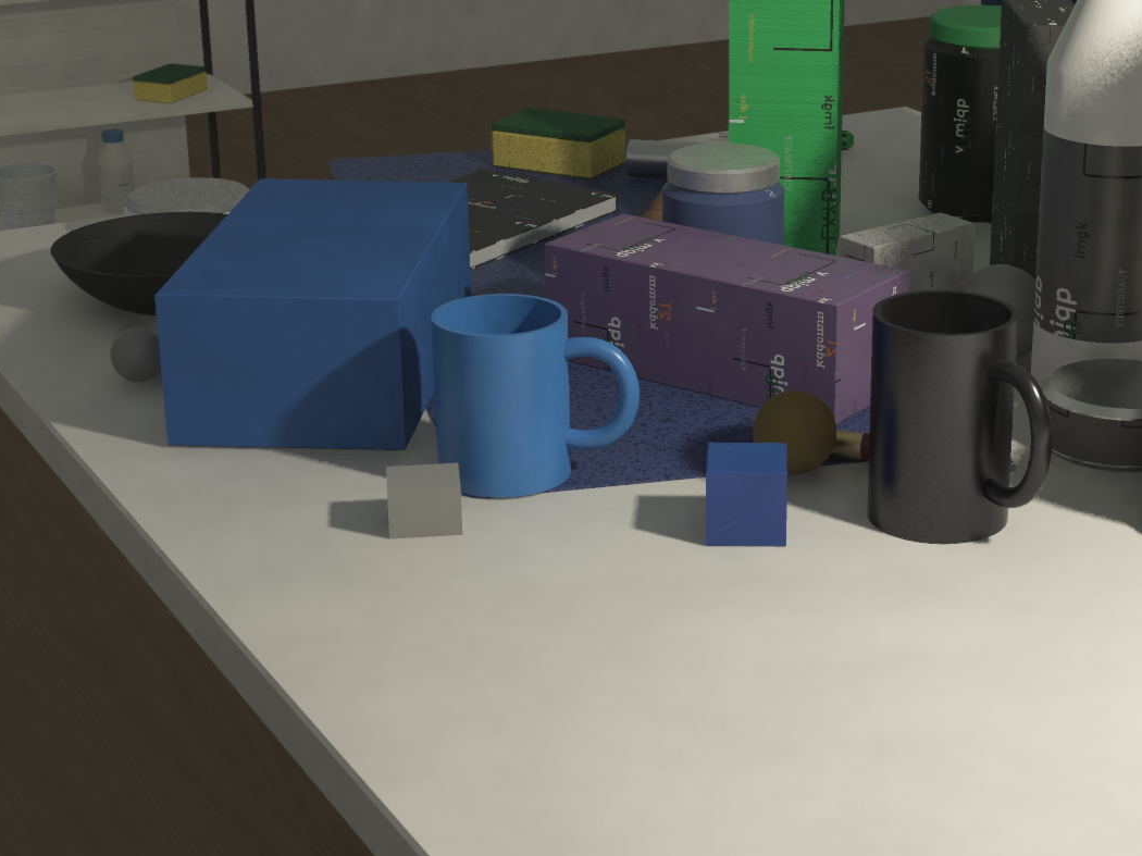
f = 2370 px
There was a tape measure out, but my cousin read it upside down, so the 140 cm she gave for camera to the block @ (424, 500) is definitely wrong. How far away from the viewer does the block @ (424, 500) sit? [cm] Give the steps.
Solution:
True size ≈ 3.5 cm
Endpoints: (387, 502), (460, 498)
Apparent size = √((460 − 387)² + (502 − 498)²) = 73 px
Depth = focal length × true size ÷ apparent size = 2370 × 3.5 ÷ 73 = 113.6 cm
